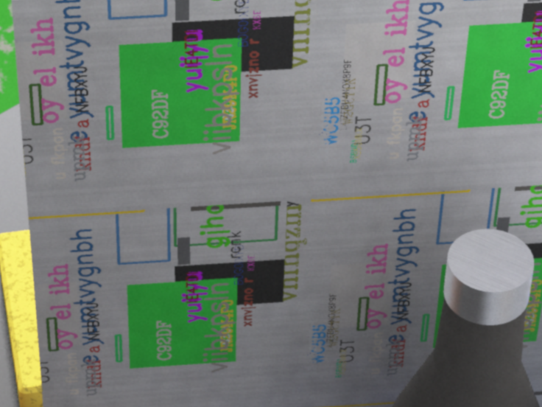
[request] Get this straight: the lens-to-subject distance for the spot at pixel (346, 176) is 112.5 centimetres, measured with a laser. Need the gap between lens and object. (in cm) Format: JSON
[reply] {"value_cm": 112.5}
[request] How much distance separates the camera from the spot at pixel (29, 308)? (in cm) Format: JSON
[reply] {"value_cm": 140.3}
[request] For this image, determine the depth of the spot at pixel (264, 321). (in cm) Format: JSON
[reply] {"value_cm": 119.7}
